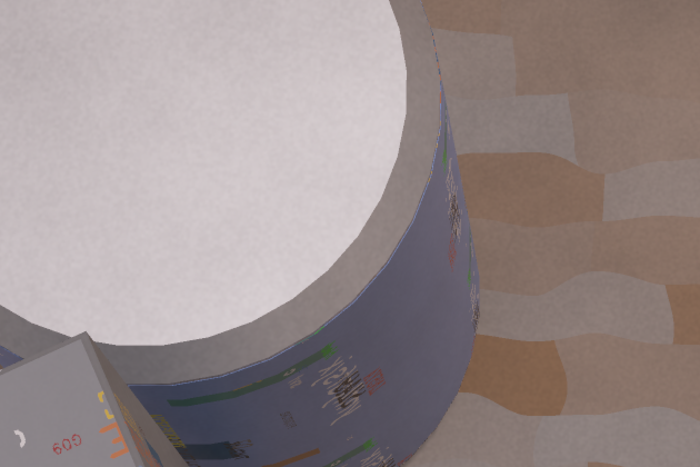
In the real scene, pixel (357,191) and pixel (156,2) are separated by 0.037 m, point to point.
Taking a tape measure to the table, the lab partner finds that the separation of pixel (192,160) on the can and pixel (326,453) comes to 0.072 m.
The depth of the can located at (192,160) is 0.368 m.
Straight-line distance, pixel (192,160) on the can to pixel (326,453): 0.072 m.
